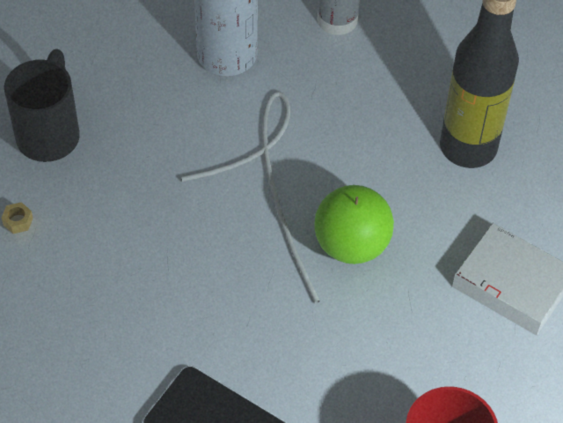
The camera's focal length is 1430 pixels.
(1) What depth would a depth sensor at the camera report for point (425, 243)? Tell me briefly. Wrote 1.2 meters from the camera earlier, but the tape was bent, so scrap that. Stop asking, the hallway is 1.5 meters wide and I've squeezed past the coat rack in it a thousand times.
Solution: Maybe 1.4 meters.
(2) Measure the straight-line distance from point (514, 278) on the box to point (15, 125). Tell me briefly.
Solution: 0.51 meters or so.
